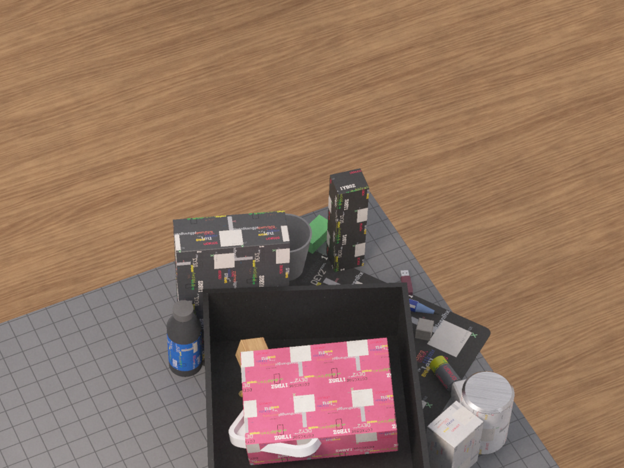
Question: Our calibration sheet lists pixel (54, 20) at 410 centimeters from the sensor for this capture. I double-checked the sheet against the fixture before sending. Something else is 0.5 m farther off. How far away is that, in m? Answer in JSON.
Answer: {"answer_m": 4.6}

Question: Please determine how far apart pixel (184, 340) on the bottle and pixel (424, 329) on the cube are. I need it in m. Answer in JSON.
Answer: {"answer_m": 0.37}

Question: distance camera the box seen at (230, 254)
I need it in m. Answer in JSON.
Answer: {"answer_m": 2.59}

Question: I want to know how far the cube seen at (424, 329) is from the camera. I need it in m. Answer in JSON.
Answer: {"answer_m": 2.72}

